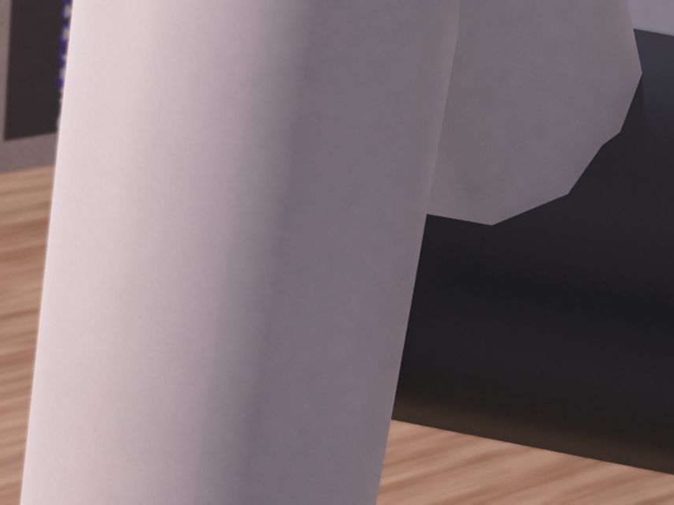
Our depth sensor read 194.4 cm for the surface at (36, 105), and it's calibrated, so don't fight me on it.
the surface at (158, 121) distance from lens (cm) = 50.8
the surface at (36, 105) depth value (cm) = 194.4
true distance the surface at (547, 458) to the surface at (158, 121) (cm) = 119
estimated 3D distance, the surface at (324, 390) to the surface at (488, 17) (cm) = 10.2
